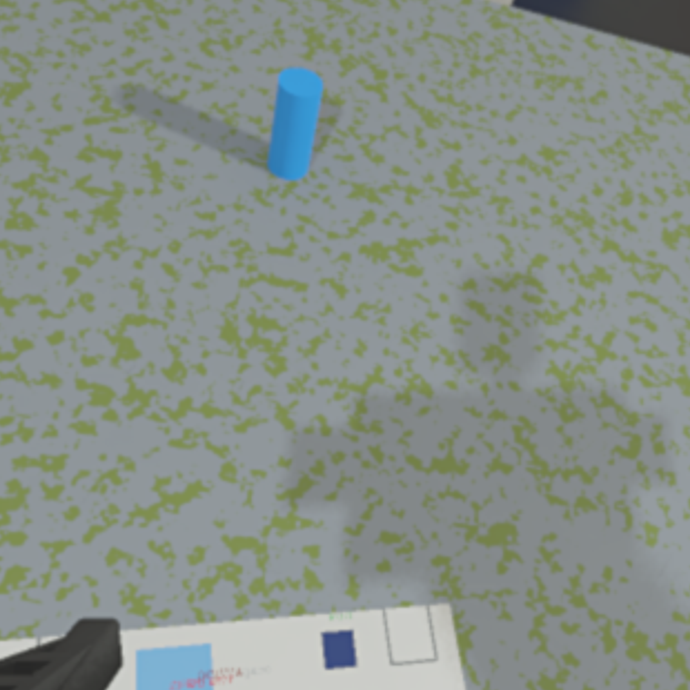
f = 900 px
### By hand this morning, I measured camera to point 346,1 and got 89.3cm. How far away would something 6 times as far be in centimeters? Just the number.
535.8

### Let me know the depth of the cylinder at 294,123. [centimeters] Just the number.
68.7

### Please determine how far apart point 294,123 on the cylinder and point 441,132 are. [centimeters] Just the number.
17.1

